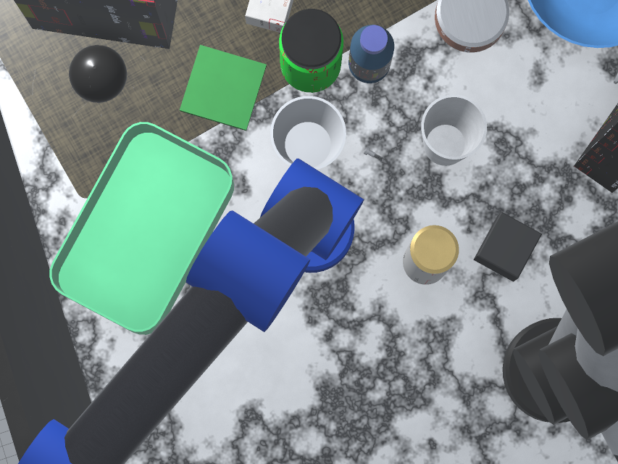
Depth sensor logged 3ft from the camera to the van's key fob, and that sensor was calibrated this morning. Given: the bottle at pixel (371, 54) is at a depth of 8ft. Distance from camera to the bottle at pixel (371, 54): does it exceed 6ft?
yes

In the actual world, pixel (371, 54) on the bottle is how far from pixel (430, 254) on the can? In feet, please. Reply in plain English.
It comes to 1ft.

